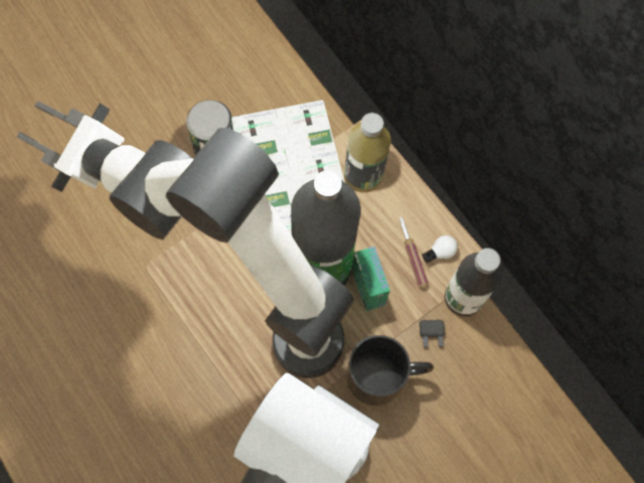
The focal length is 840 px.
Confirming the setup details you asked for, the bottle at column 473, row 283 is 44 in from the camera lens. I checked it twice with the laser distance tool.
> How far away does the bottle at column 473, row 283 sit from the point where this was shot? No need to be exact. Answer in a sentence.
The range from the camera to the bottle at column 473, row 283 is 44 in.
